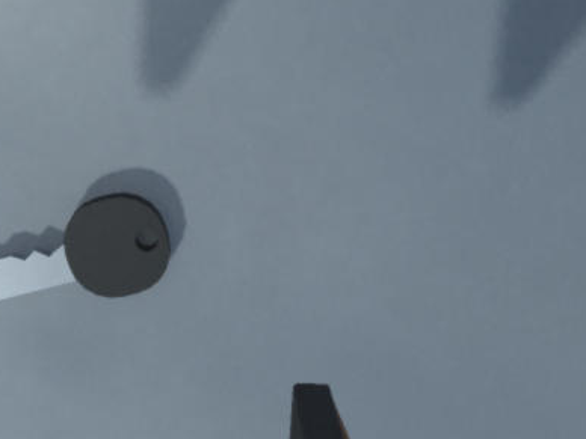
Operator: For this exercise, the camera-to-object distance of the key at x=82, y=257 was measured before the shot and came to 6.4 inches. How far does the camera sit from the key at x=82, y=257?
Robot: 6.4 inches
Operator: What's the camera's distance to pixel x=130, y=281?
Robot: 6.5 inches
